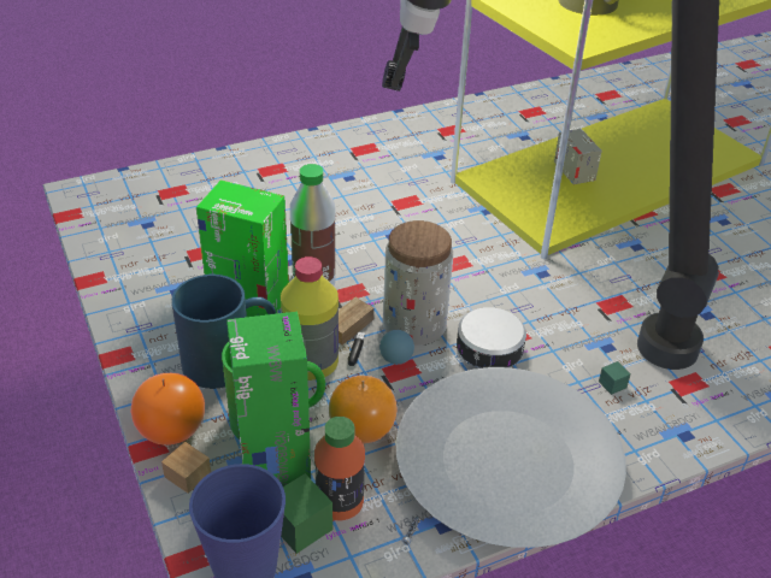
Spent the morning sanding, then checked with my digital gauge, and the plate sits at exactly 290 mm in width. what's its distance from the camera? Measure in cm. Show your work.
True span ≈ 29.0 cm (your figure)
Opposite edges: (398, 435), (624, 480)
Span in the image = √((624 − 398)² + (480 − 435)²) = 230 px
Focal length ≈ 960 px
Depth = focal length × true span / span in the image = 960 × 29.0 / 230 = 121.0 cm
